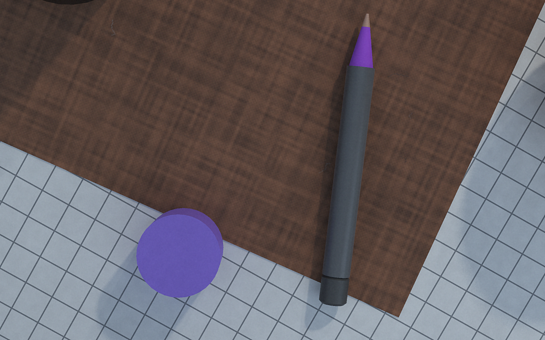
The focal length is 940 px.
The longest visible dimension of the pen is 0.111 metres.
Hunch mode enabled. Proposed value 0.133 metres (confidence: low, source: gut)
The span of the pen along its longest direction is 0.111 metres.
